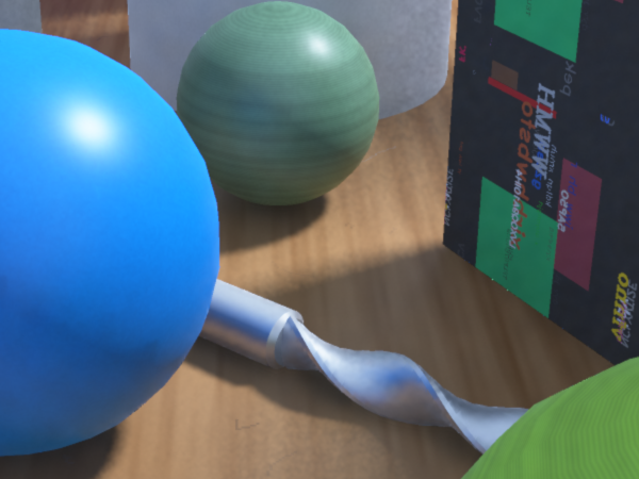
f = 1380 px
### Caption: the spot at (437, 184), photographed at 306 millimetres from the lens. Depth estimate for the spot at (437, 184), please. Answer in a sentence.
It's 306 millimetres, as stated.

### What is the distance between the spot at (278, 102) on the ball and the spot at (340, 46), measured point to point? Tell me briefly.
19 millimetres

